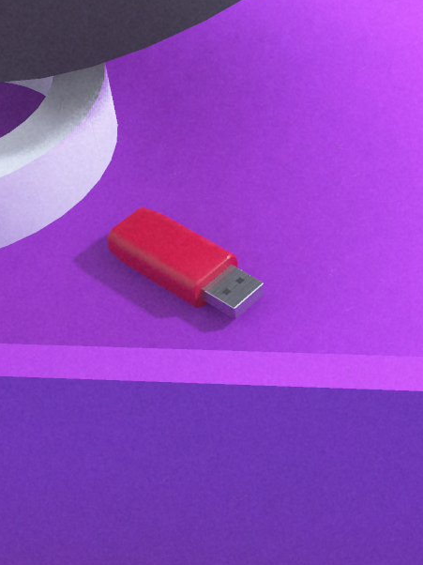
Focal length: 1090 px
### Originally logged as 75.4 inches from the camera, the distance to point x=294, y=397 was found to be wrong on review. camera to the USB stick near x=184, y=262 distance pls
11.6 inches

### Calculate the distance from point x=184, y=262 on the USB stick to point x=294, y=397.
4.6 inches

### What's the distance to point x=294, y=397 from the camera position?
7.2 inches

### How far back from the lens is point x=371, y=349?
11 inches

